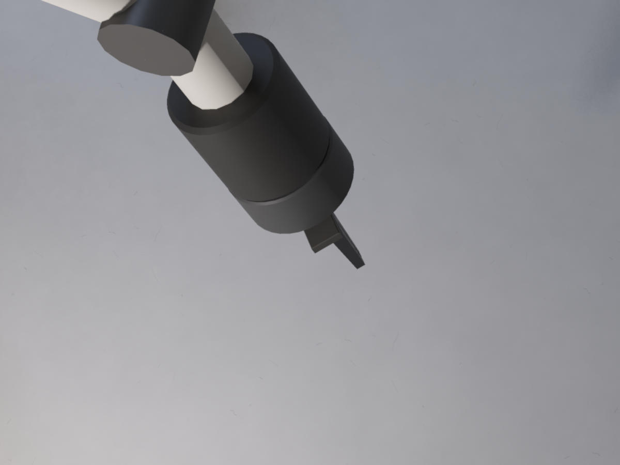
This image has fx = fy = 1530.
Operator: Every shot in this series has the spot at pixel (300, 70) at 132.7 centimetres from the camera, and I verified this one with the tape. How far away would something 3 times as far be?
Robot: 398.1 centimetres
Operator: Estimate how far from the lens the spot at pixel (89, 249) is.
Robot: roughly 126.9 centimetres
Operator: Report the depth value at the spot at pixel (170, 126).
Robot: roughly 130.8 centimetres
